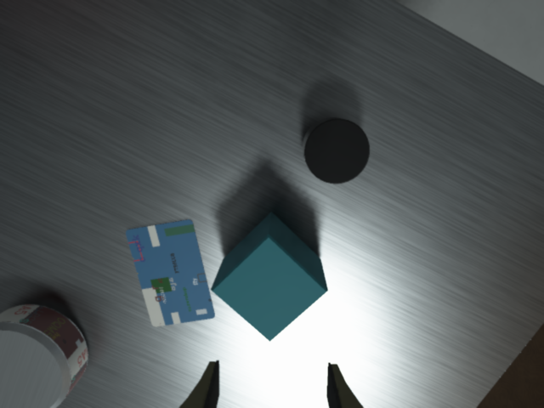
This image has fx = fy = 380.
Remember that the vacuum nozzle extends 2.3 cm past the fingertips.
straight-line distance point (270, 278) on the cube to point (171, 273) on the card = 10 cm
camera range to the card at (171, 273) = 30 cm
